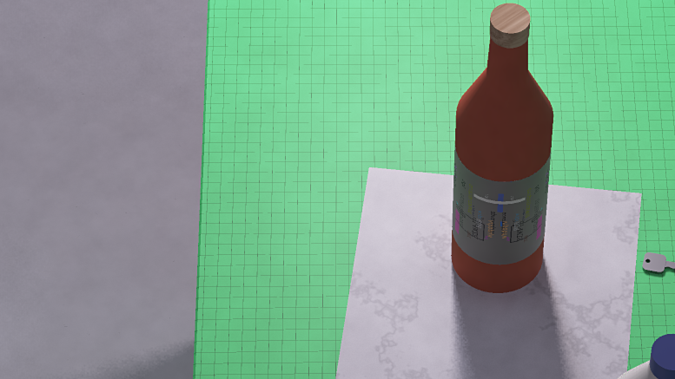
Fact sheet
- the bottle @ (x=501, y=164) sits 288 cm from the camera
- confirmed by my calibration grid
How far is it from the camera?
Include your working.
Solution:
Distance from the camera = 288.0 cm (from the question)
No estimate is needed, so the answer is 288.0 cm.
